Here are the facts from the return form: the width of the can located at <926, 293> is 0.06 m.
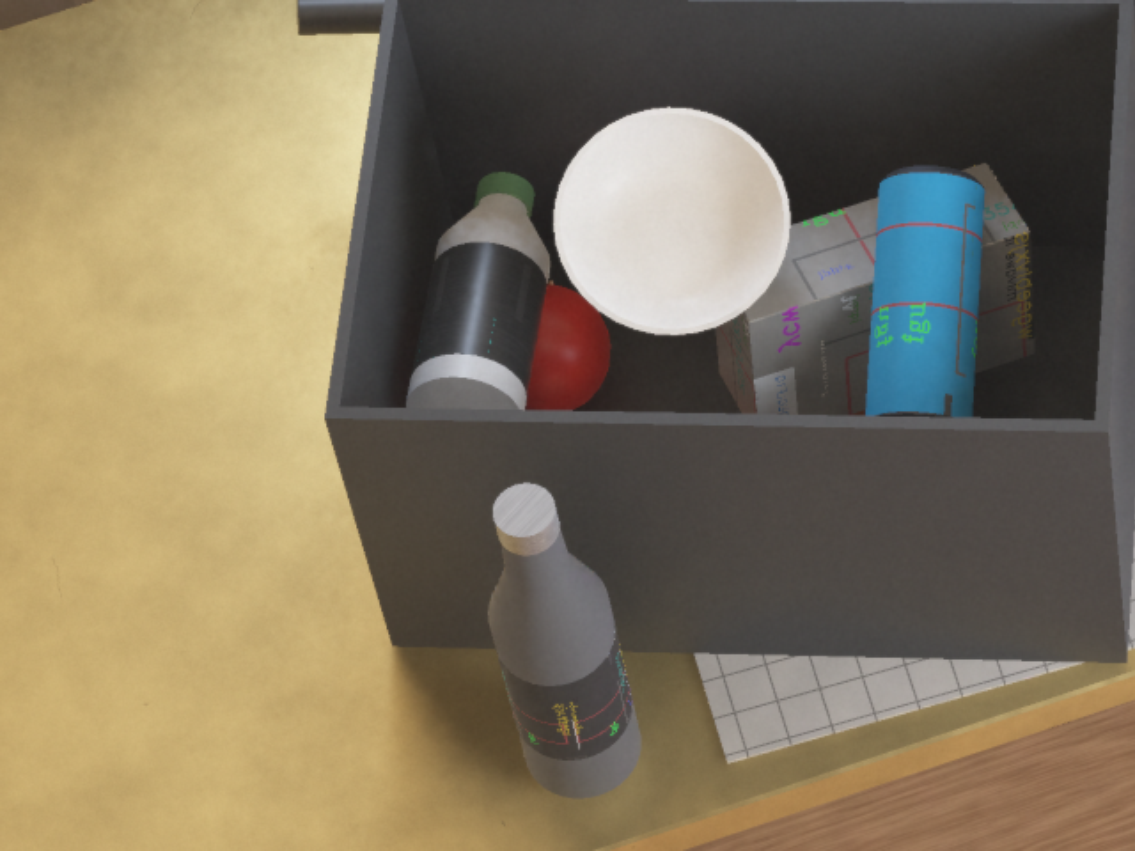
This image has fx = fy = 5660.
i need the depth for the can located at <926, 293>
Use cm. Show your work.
Real span = 6.0 cm (as stated)
Edges: (874, 289), (978, 295)
Apparent span = sqrt((978 - 874)^2 + (295 - 289)^2) = 104 px
Distance = focal length * real span / apparent span = 5660 * 6.0 / 104 = 326.5 cm
